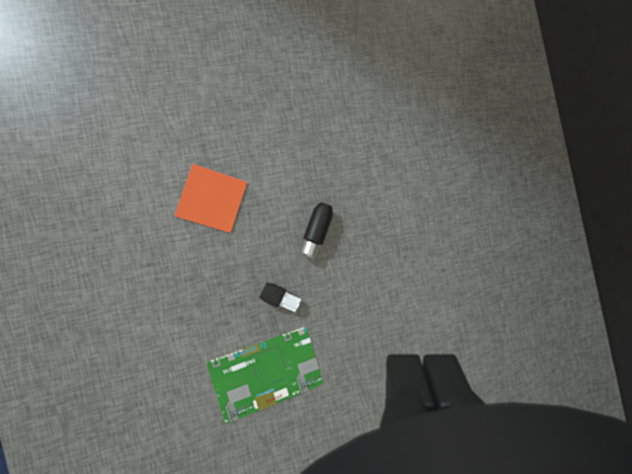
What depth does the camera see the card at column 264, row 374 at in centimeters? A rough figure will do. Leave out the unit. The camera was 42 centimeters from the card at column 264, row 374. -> 42
